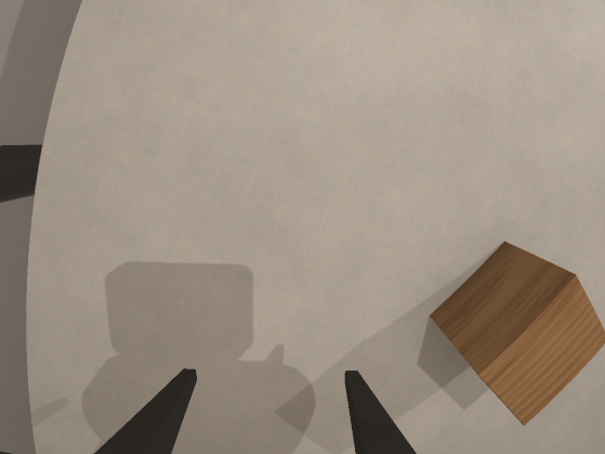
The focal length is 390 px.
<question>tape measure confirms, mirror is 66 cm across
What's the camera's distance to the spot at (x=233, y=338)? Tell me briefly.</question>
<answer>Its depth is about 24.3 cm.</answer>
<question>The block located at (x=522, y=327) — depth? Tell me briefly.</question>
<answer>About 17 cm.</answer>
